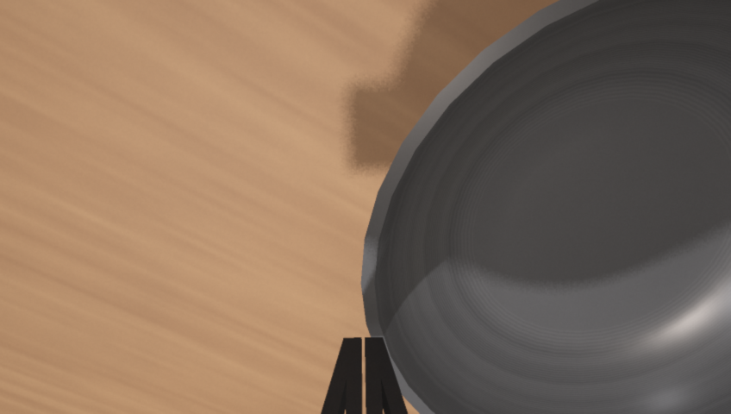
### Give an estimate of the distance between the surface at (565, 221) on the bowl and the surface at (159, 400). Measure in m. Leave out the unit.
0.136

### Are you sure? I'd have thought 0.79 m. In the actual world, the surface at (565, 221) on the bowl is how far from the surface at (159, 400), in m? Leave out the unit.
0.136

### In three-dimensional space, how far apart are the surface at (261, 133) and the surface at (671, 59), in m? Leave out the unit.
0.095

